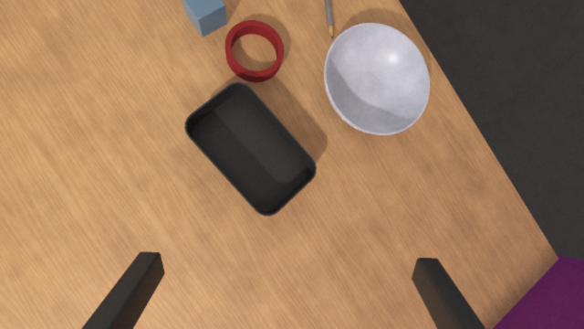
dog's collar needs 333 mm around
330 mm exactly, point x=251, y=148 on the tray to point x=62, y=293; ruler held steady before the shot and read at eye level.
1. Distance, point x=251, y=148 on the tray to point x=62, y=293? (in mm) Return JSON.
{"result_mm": 330}
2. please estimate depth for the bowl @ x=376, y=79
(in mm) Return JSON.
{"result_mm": 477}
